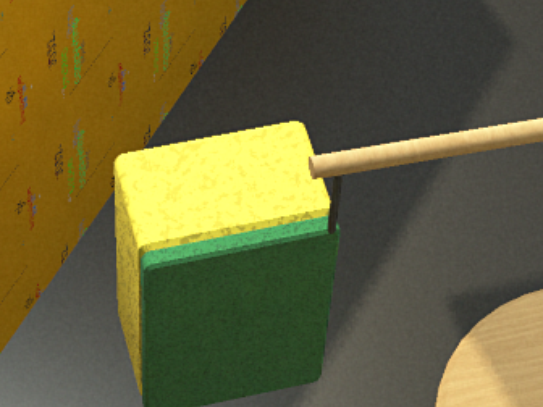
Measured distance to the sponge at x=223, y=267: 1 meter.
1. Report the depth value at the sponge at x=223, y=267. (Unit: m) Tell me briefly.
That's 1 meter.
